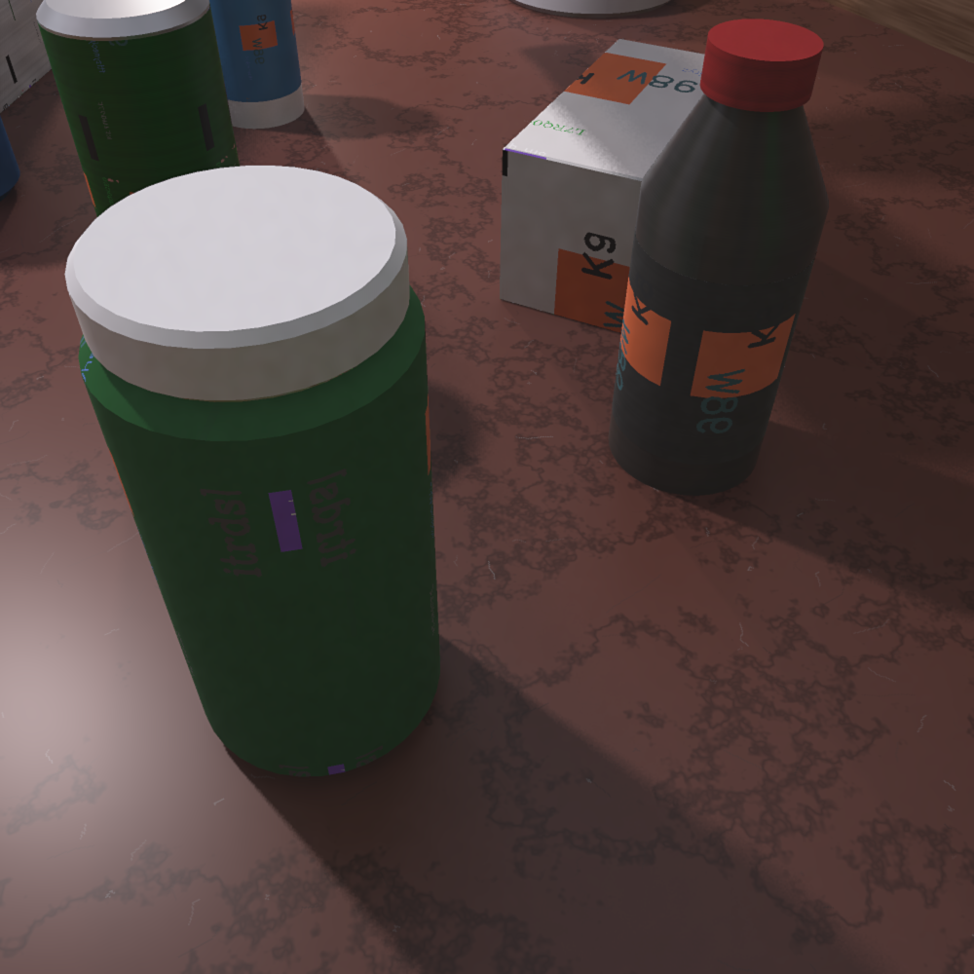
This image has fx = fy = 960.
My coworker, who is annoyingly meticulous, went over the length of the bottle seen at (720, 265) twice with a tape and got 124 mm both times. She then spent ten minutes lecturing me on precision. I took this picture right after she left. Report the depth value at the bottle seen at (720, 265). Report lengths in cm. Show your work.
Actual size = 12.4 cm (from the question)
Edge pixels: (655, 488), (782, 21)
Apparent size = sqrt((782 - 655)^2 + (488 - 21)^2) = 484 px
Distance from the camera = focal length * actual size / apparent size = 960 * 12.4 / 484 = 24.6 cm
